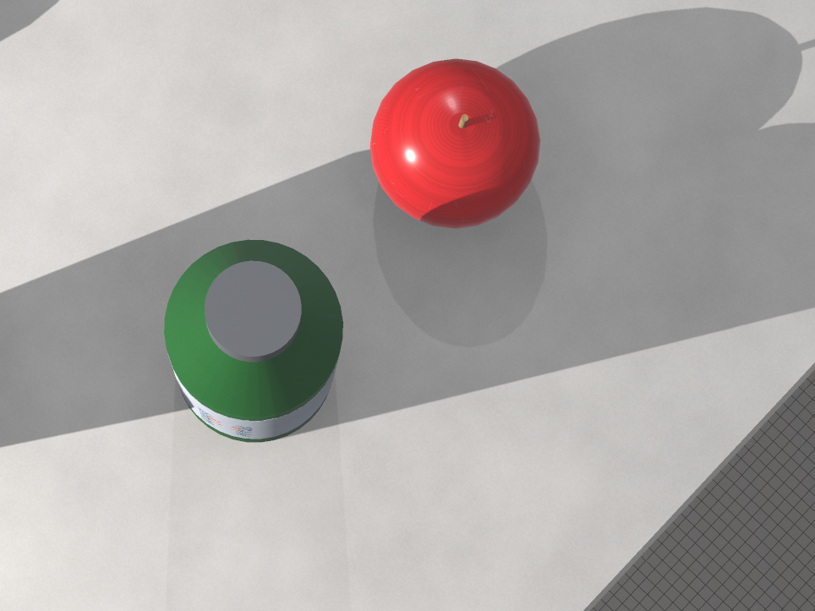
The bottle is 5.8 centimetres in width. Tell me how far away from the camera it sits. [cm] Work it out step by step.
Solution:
Actual size = 5.8 cm (as stated)
Endpoints: (172, 368), (341, 312)
Size in pixels = √((341 - 172)² + (368 - 312)²) = 178 px
Focal length ≈ 2070 px
Distance from the camera = focal length × actual size / size in pixels = 2070 × 5.8 / 178 = 67.4 cm
